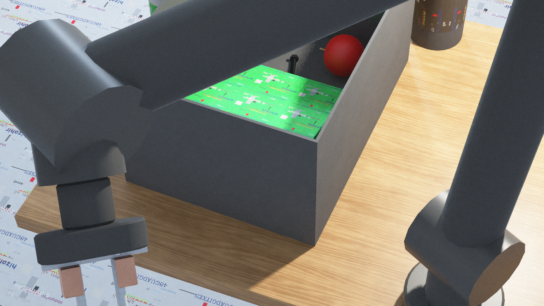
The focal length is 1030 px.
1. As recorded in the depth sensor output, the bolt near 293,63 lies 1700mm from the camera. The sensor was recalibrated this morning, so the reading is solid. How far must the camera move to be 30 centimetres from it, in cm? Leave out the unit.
140
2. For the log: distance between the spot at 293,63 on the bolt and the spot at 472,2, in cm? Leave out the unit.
128
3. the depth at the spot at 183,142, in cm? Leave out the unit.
142.6
